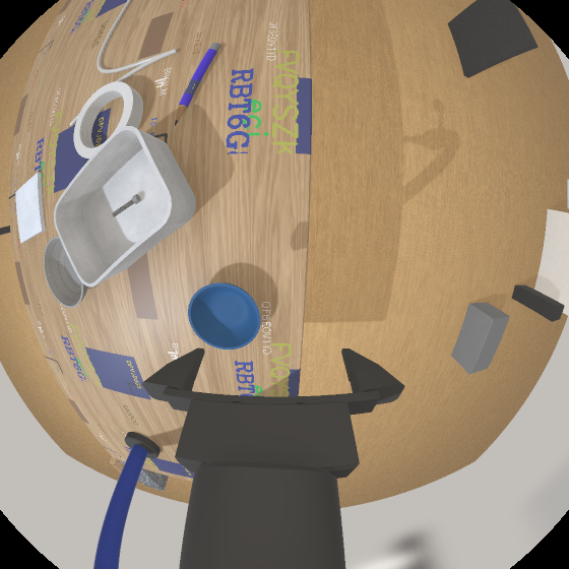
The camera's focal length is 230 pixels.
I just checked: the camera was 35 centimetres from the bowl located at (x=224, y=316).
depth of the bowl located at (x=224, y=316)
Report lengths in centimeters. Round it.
35 centimetres

